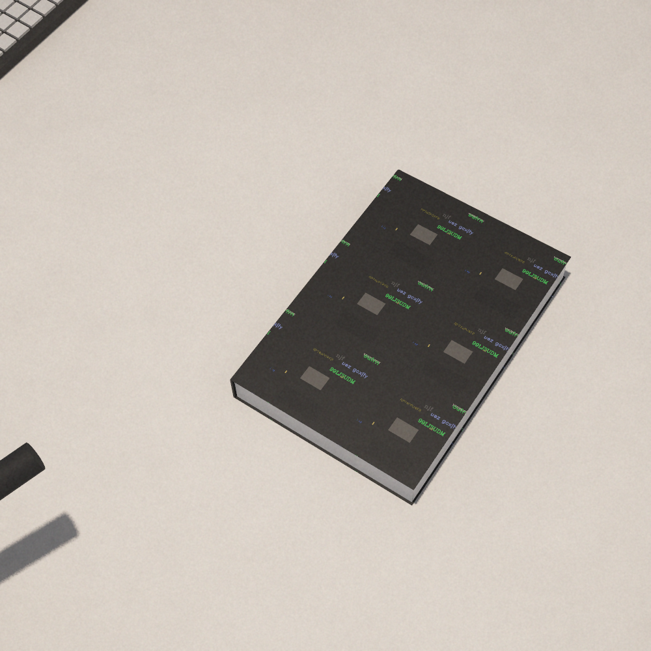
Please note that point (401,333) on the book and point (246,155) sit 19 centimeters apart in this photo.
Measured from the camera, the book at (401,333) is 70.7 centimeters away.
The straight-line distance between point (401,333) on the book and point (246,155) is 19 centimeters.
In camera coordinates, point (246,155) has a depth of 81 centimeters.
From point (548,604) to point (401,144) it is 33.5 centimeters.
